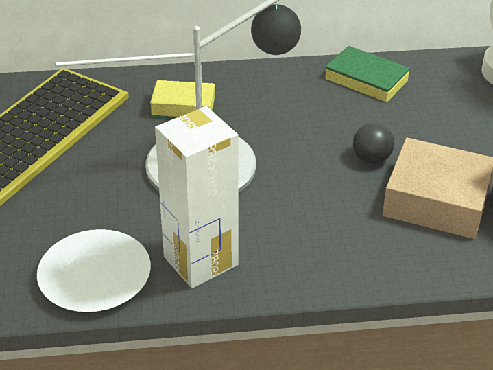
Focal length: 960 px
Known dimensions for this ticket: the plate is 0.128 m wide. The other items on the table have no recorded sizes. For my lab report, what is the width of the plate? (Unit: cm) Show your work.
True span ≈ 12.8 cm (given)
Answer: 12.8 cm
